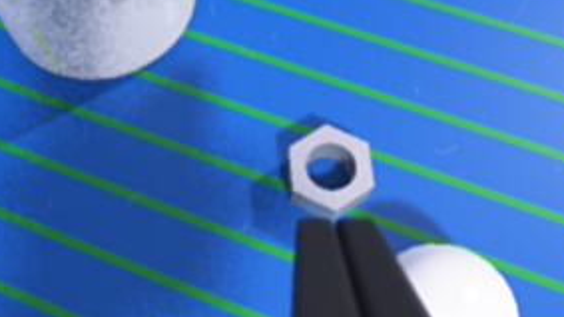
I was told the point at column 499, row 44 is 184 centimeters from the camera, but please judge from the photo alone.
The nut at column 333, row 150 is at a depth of 22 centimeters.
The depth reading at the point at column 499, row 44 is 25 centimeters.
